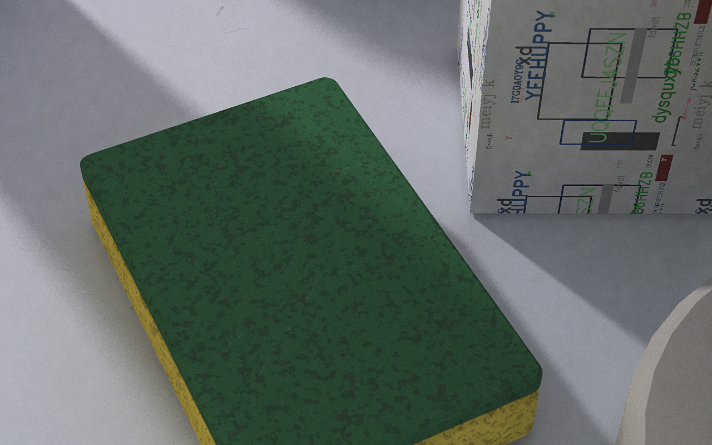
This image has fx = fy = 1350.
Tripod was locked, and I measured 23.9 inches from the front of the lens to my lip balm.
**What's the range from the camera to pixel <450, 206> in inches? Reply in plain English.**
Approximately 14.6 inches.

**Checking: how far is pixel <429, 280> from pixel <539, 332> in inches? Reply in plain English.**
Looks like 1.5 inches.

